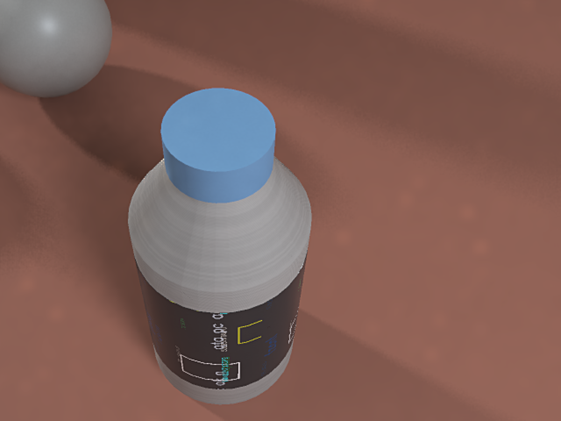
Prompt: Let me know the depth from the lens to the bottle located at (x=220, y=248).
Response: about 0.189 m

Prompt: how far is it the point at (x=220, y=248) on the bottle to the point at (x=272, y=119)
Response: about 0.038 m

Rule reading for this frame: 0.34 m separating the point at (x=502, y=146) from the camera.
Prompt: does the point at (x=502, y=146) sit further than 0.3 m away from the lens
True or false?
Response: true

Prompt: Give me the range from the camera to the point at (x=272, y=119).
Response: about 0.178 m

